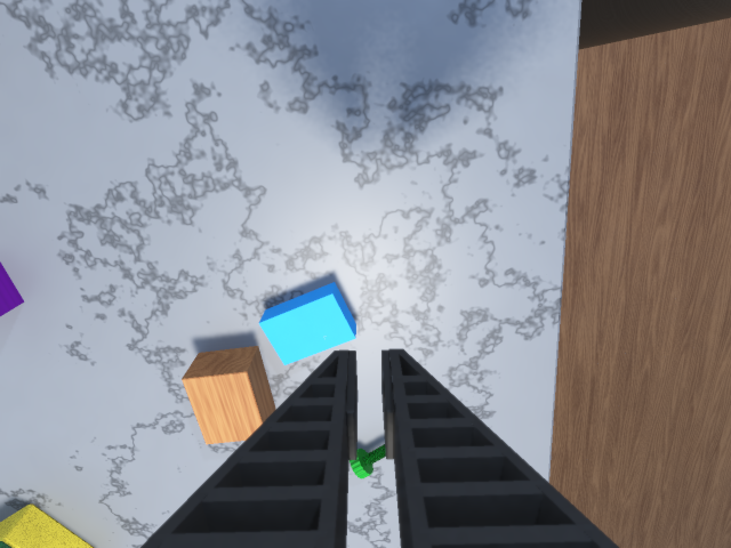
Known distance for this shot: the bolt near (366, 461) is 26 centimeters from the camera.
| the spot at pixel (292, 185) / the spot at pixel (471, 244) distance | 9.4 centimeters. |
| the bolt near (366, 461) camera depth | 26 centimeters. |
